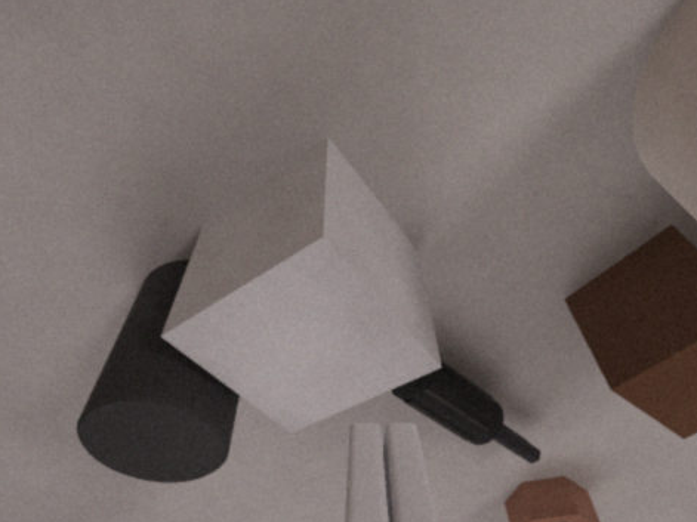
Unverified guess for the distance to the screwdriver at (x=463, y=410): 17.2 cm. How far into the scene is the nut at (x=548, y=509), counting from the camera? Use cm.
25.6 cm
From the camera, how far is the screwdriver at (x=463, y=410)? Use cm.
19.8 cm
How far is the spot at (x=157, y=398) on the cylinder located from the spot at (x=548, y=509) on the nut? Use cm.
21.6 cm
